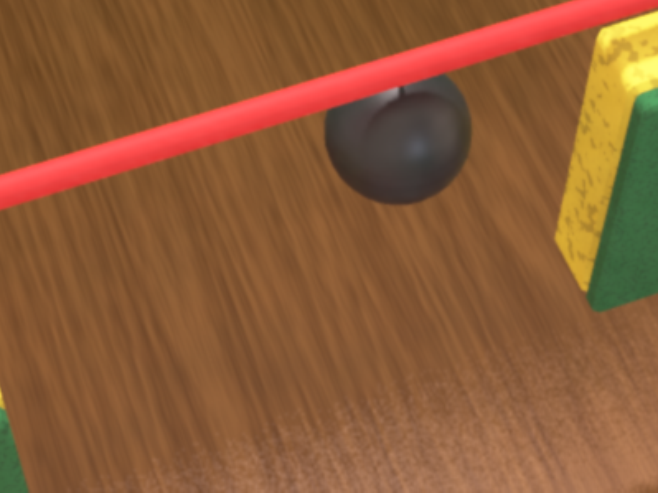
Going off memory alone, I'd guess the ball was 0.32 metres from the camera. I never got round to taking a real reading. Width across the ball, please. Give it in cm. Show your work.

Distance from the camera ≈ 44.1 cm
Opposite edges: (333, 167), (470, 125)
Size in the image = √((470 - 333)² + (167 - 125)²) = 143 px
Focal length ≈ 1880 px
Real size = distance from the camera · size in the image / focal length = 44.1 · 143 / 1880 = 3.4 cm
